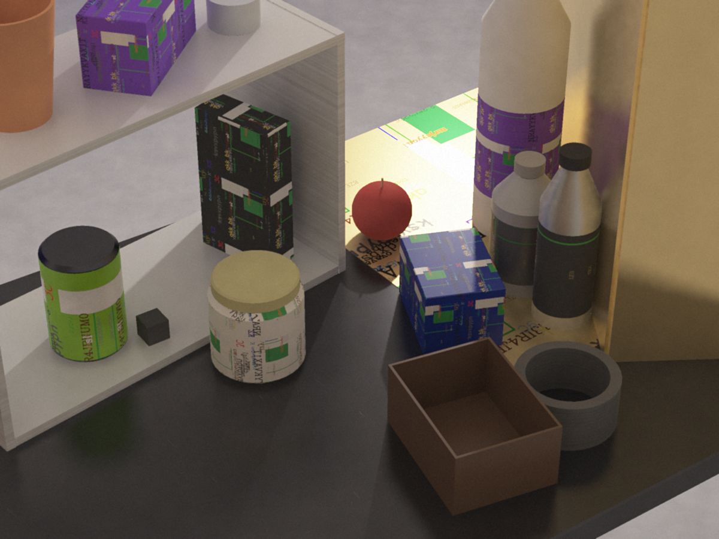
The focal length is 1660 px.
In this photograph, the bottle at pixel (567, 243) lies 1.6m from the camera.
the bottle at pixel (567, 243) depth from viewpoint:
1.6m
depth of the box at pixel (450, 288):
1.6m
